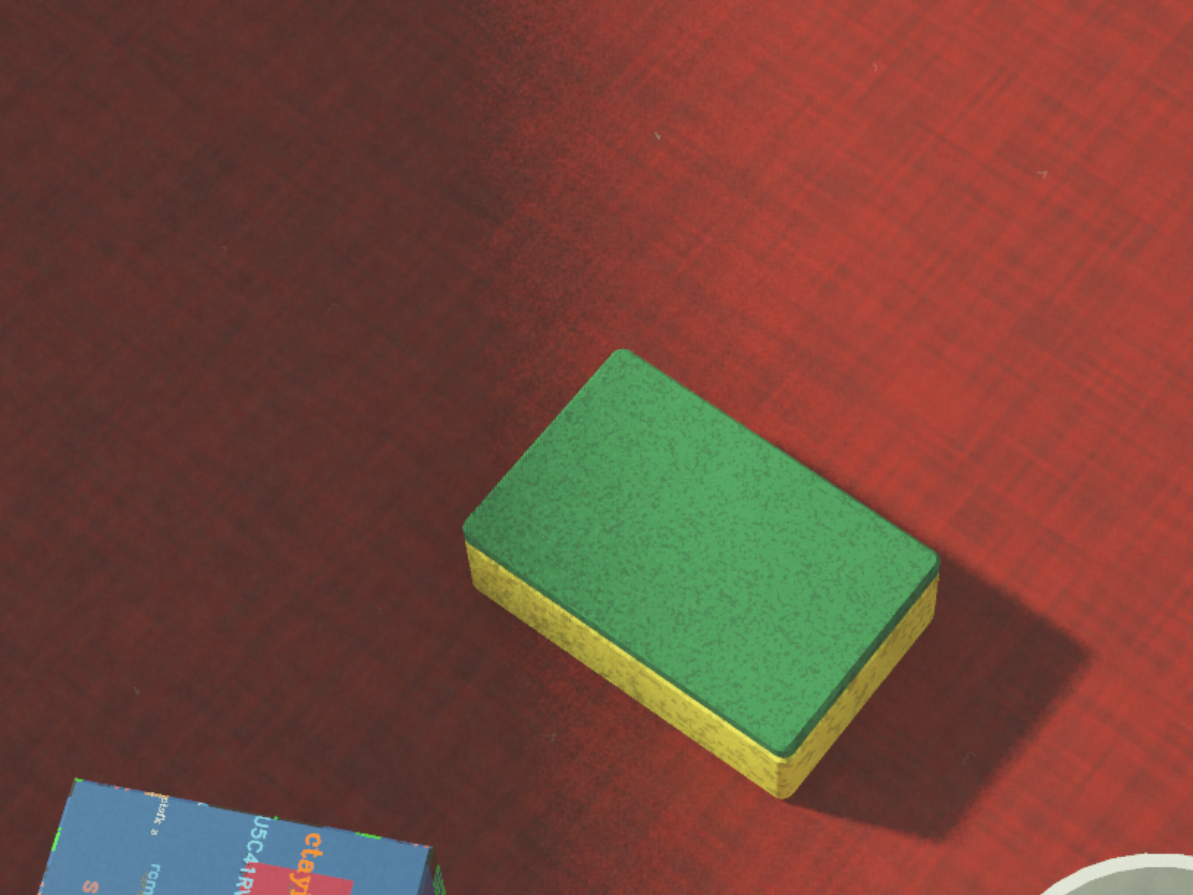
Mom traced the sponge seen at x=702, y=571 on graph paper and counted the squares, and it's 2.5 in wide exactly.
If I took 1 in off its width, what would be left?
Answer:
That comes to 1.5 in.
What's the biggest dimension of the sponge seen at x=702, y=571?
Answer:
3.7 in end to end.
